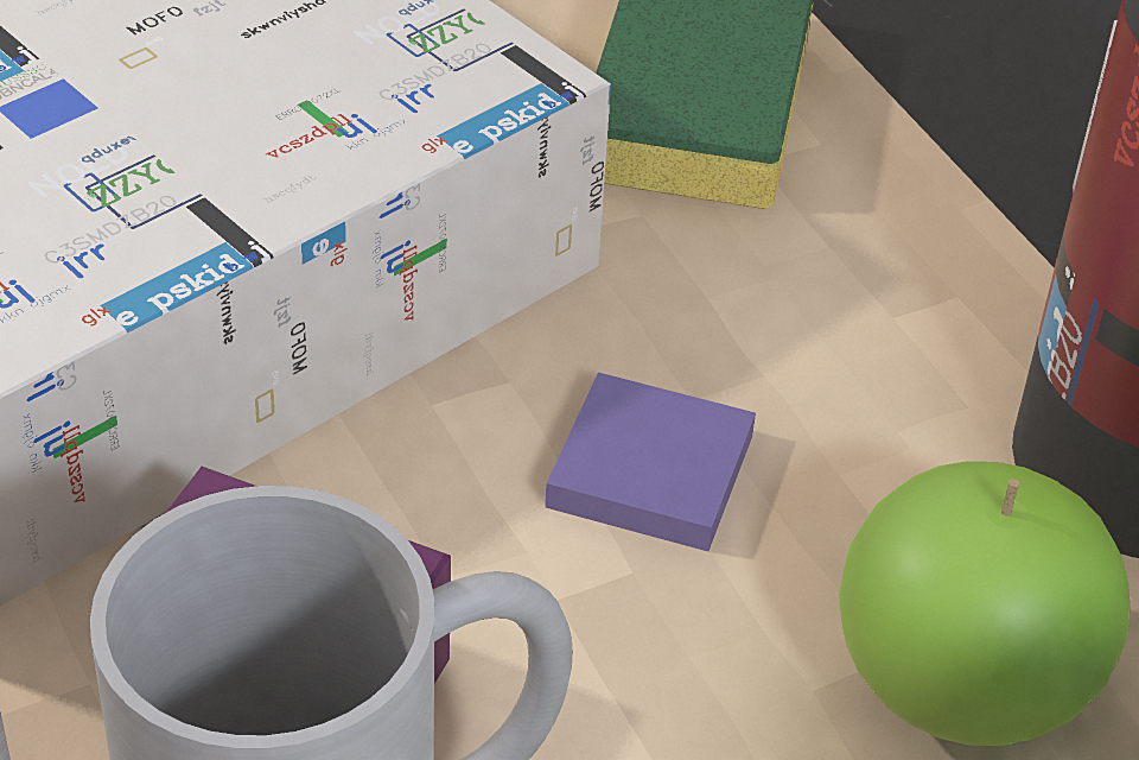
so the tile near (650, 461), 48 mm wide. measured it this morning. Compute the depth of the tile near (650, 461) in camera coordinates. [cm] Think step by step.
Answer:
True size: about 4.8 cm, as given
Opposite edges: (567, 437), (733, 482)
Size in the image = sqrt((733 - 567)^2 + (482 - 437)^2) = 172 px
Focal length: about 2280 px
Depth = focal length * true size / size in the image = 2280 * 4.8 / 172 = 63.6 cm
